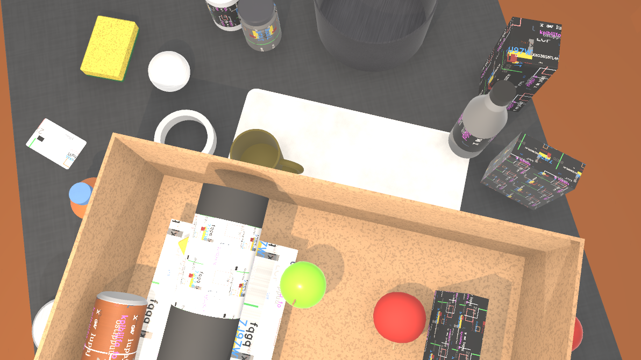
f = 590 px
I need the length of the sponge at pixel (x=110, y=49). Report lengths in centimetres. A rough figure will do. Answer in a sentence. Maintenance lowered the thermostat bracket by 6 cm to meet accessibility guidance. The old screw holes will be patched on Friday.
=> The true length of the sponge at pixel (x=110, y=49), not its pixel size, is 11 cm.
